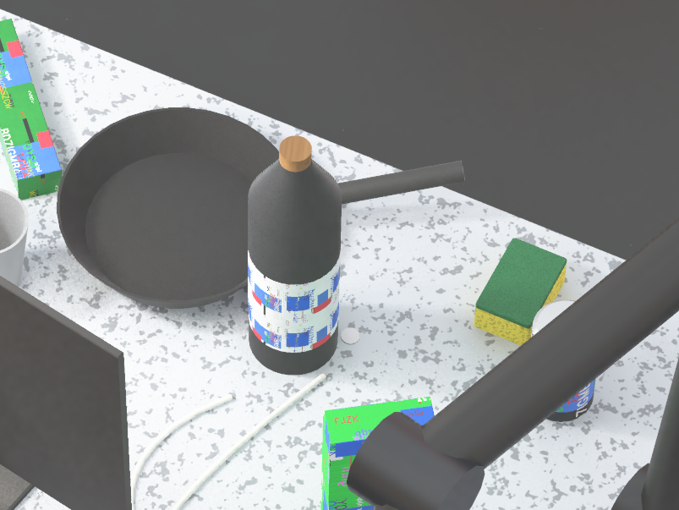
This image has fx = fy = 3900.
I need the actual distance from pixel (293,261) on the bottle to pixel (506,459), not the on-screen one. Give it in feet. Close to 1 ft.
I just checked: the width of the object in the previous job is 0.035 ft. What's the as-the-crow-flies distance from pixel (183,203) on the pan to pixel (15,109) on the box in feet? About 0.6 ft.
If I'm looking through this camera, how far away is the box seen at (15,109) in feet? Estimated at 12.9 ft.
